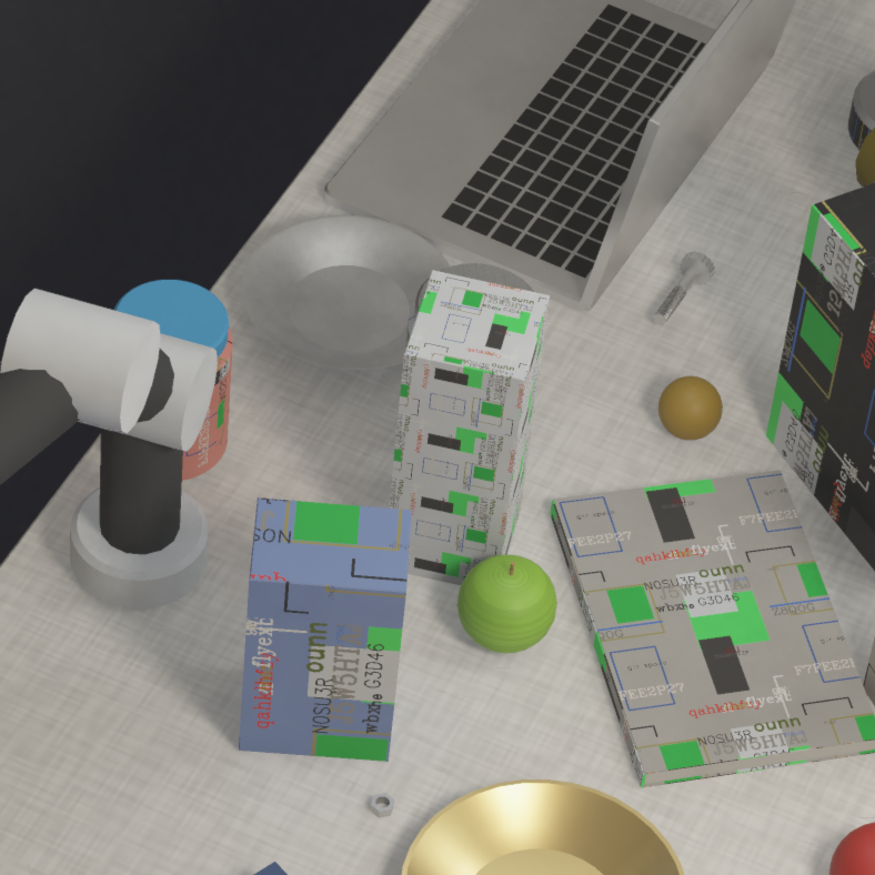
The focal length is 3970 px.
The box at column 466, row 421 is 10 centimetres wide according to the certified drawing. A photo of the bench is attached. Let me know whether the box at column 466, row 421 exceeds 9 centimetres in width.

yes

